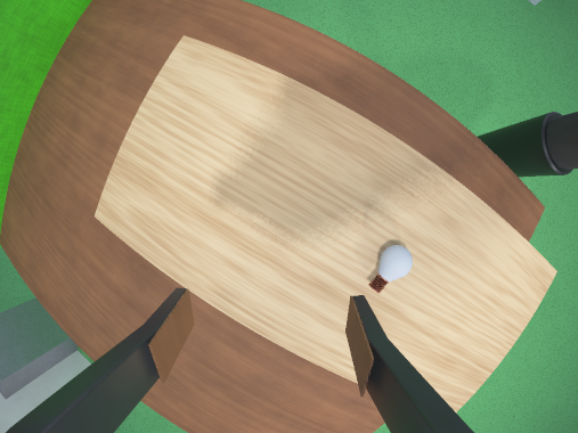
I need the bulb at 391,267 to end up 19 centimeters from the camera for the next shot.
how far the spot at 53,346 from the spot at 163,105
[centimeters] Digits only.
176
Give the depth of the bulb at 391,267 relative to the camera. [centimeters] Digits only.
26
